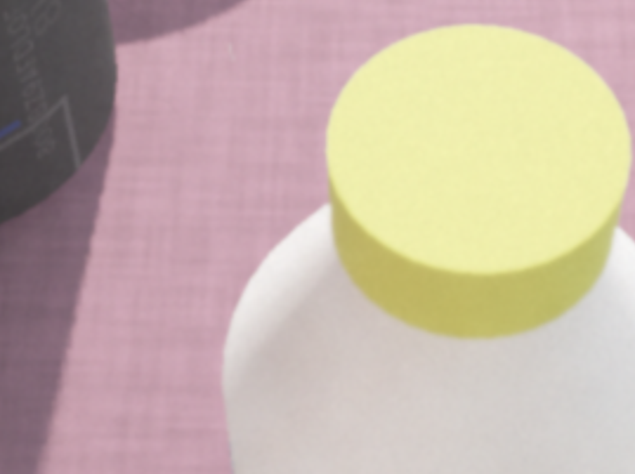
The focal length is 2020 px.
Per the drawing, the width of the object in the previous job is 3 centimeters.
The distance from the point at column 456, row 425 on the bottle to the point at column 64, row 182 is 18 centimeters.
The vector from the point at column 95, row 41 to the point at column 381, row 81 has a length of 17 centimeters.
